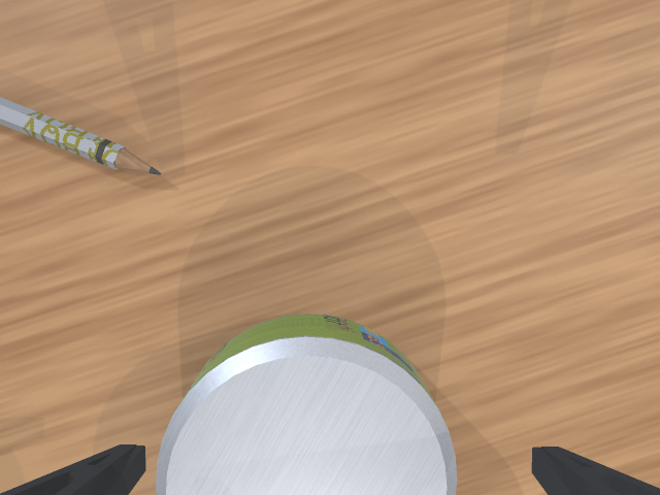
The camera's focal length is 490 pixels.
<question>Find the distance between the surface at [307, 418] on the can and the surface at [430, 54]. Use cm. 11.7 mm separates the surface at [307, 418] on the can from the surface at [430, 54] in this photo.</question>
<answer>11.7 mm can't be right. It looks like about 11.7 cm.</answer>
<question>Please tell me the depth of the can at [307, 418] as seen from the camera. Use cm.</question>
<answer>13.3 cm.</answer>
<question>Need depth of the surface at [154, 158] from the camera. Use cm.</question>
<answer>15.9 cm.</answer>
